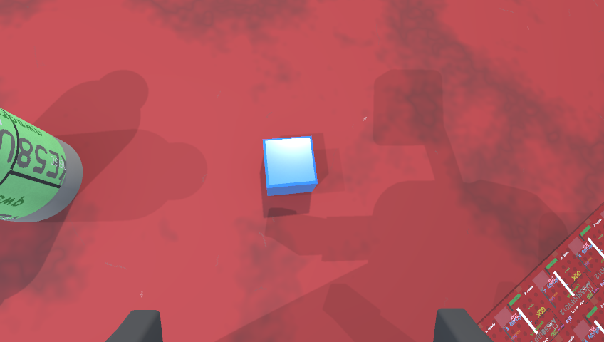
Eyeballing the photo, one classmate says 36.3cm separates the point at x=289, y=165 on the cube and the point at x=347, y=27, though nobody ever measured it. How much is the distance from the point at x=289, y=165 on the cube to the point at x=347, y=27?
Roughly 12.1cm in a straight line.
